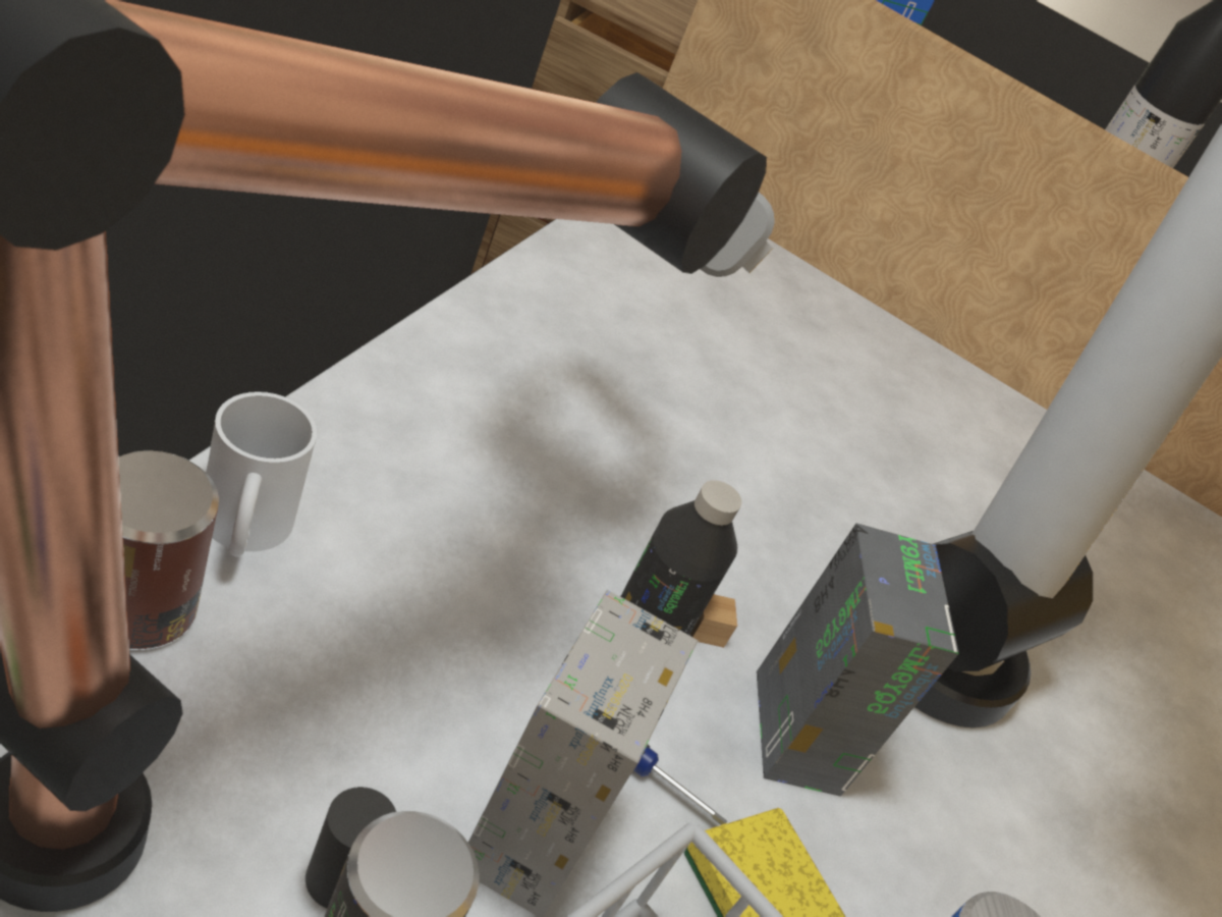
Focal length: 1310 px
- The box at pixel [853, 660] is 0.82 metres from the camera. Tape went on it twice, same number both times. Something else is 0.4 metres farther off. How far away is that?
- That would be 1.22 metres.
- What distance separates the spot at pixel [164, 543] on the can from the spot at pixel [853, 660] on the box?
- Straight-line distance, the spot at pixel [164, 543] on the can to the spot at pixel [853, 660] on the box: 0.421 metres.
